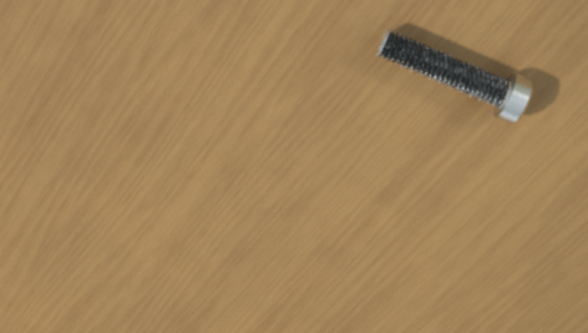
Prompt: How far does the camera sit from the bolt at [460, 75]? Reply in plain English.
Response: I'd estimate 26.7 cm.

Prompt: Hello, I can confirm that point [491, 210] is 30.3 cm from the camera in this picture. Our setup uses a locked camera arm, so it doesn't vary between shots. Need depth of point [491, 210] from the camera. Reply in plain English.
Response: It's 30.3 cm.

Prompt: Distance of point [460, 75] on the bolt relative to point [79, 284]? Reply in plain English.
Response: 20.3 cm

